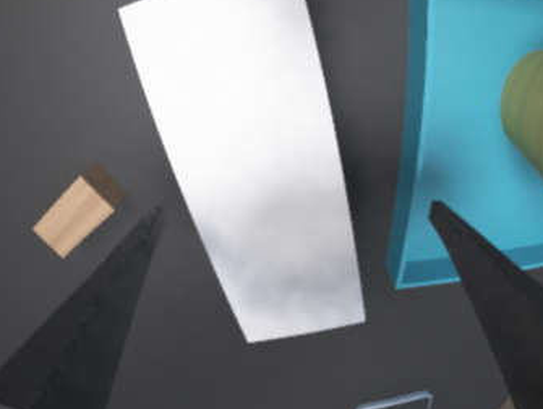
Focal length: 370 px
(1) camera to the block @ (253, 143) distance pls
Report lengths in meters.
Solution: Estimated at 0.133 m.
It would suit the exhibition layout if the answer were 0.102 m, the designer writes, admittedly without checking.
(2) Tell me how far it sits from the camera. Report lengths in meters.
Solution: Looks like 0.133 m.
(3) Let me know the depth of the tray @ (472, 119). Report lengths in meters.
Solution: Somewhere near 0.172 m.
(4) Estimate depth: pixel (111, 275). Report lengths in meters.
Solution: Maybe 0.092 m.
